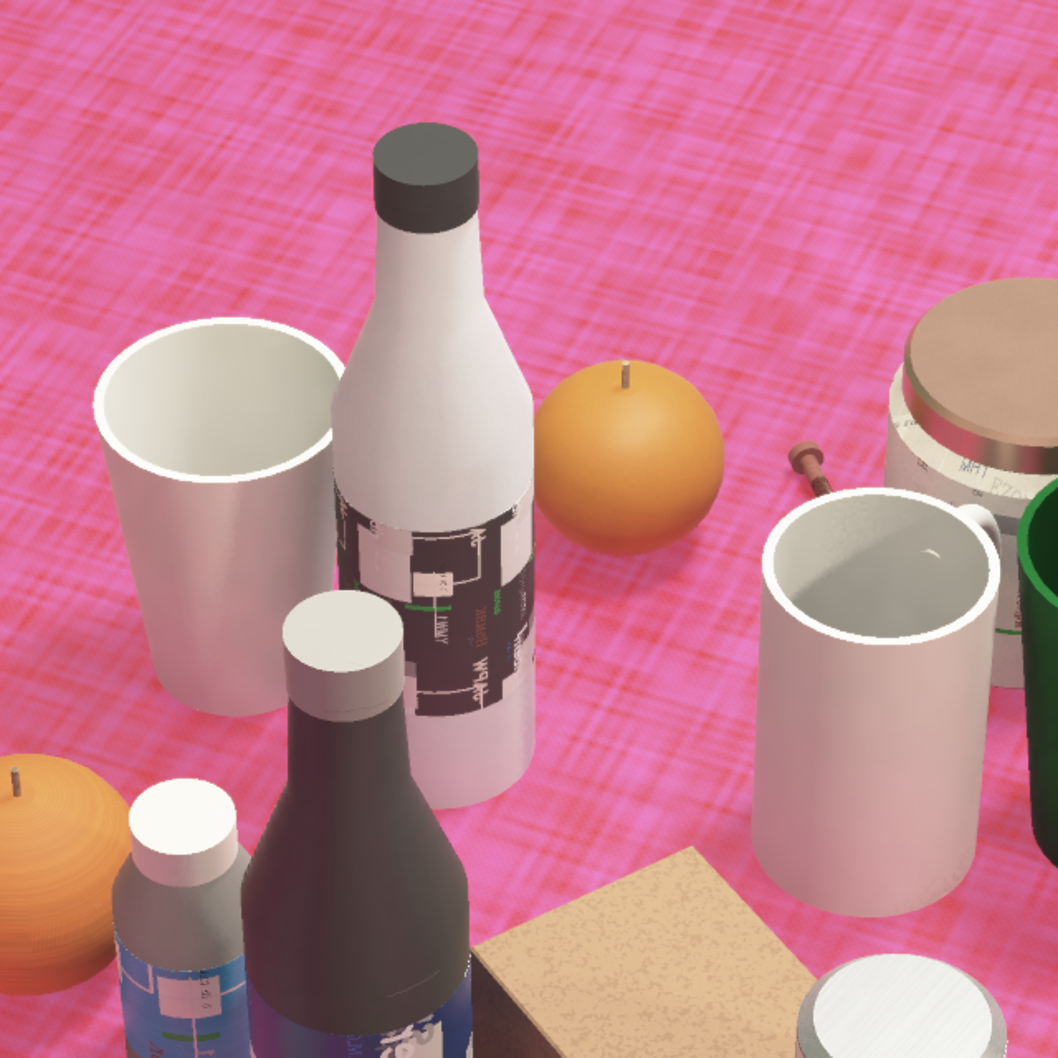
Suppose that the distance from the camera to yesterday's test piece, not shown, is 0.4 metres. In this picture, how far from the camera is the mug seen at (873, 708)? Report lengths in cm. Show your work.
Physical size: about 13.0 cm
Endpoints: (850, 914), (888, 488)
Size in pixels = sqrt((888 - 850)^2 + (914 - 488)^2) = 428 px
Focal length: about 4350 px
Depth = focal length * physical size / size in pixels = 4350 * 13.0 / 428 = 132.1 cm
